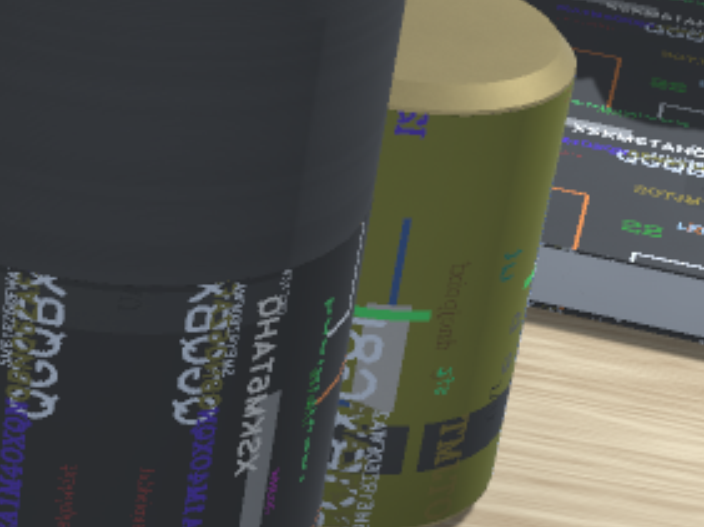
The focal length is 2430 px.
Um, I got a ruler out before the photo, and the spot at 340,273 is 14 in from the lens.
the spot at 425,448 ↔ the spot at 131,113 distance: 10 in.
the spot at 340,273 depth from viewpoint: 14 in.
